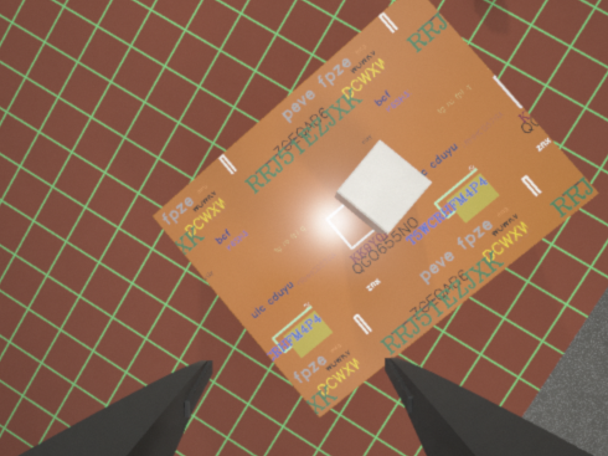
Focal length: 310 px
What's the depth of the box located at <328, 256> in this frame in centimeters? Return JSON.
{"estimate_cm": 22.1}
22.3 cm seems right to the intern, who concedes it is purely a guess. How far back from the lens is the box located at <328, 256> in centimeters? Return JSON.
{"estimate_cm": 22.1}
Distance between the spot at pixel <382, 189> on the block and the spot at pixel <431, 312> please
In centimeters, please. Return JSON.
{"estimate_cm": 10.1}
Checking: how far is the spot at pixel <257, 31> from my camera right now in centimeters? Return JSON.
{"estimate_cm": 31.3}
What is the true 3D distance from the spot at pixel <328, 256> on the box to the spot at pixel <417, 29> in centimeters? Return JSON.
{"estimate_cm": 17.2}
